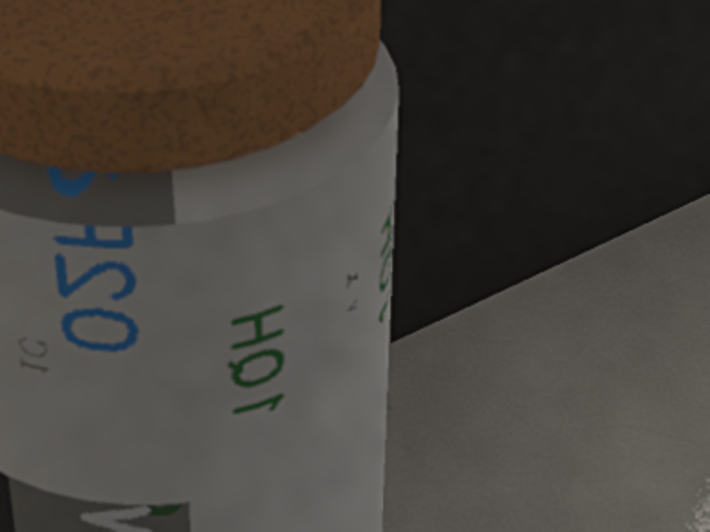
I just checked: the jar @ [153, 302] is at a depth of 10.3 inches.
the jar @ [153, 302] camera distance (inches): 10.3
